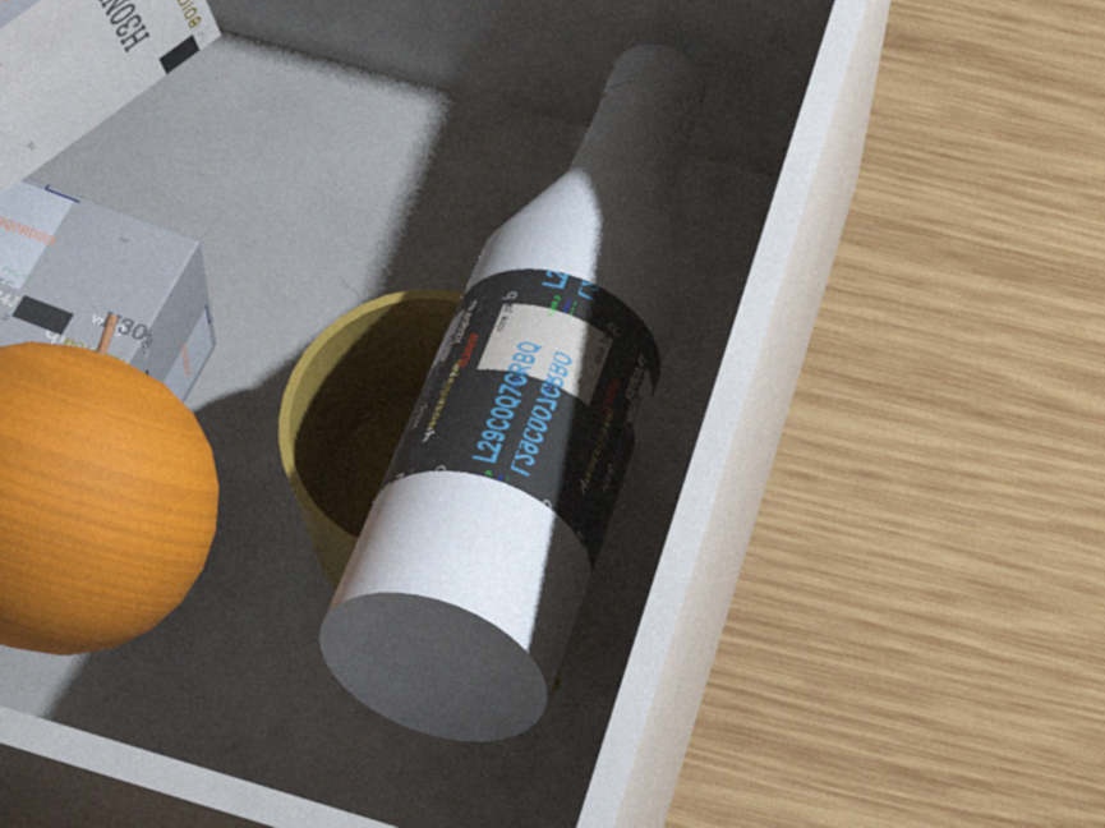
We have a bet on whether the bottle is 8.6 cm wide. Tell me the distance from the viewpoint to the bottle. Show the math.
Actual span ≈ 5.8 cm
Edges: (441, 346), (640, 431)
Apparent span = sqrt((640 - 441)^2 + (431 - 346)^2) = 216 px
Focal length ≈ 2560 px
Distance = focal length * actual span / apparent span = 2560 * 5.8 / 216 = 68.7 cm
